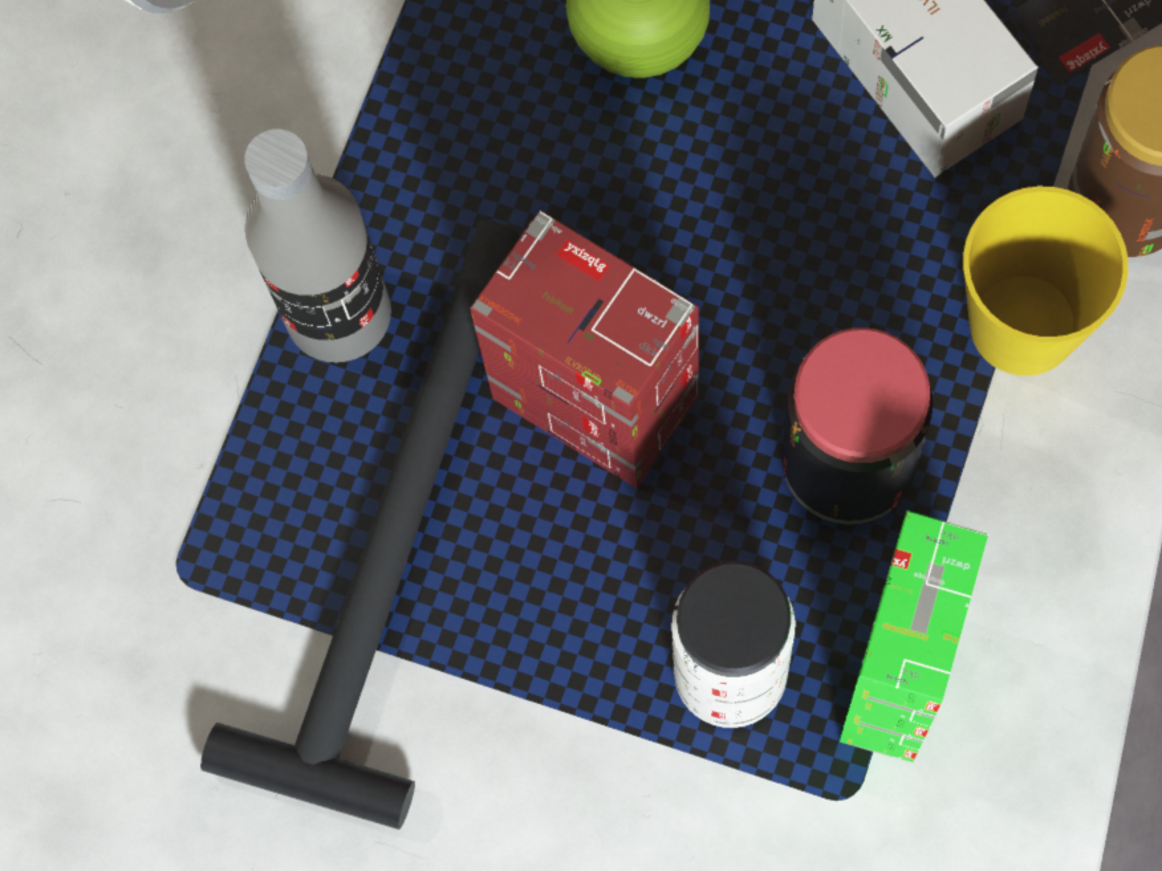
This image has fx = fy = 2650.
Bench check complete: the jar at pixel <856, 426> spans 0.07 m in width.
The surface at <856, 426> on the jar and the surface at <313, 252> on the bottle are 0.28 m apart.
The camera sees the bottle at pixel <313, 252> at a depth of 1.28 m.
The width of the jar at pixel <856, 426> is 0.07 m.
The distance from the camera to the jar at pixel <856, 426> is 1.28 m.
